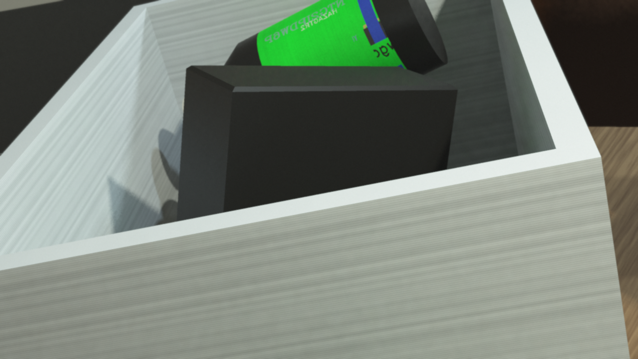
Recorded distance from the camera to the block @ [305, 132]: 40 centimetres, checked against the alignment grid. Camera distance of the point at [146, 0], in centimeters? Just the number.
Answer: 584.6
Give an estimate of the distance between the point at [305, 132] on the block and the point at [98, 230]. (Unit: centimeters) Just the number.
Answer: 13.3
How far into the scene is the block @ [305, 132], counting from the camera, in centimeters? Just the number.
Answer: 40
